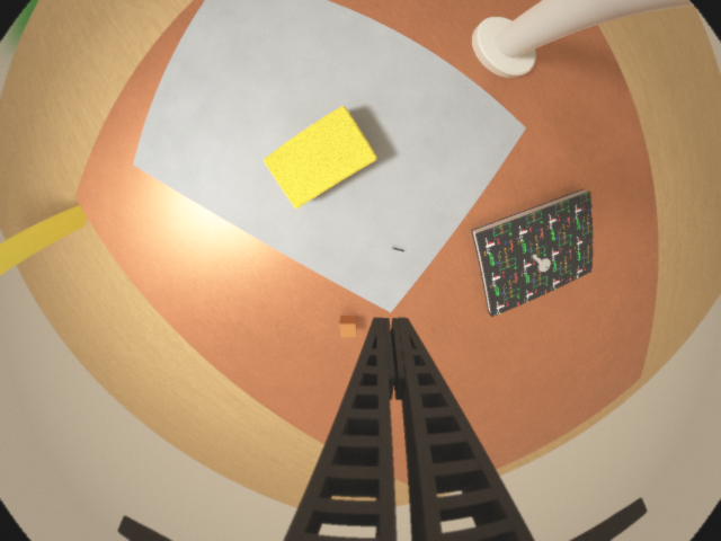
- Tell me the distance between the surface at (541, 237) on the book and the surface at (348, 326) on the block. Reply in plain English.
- From the surface at (541, 237) on the book to the surface at (348, 326) on the block it is 327 mm.
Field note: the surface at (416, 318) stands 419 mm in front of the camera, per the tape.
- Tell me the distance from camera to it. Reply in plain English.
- The camera is separated from the surface at (416, 318) by 419 mm.
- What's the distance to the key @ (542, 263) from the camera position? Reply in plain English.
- Seen from the camera, the key @ (542, 263) lies at a depth of 346 mm.
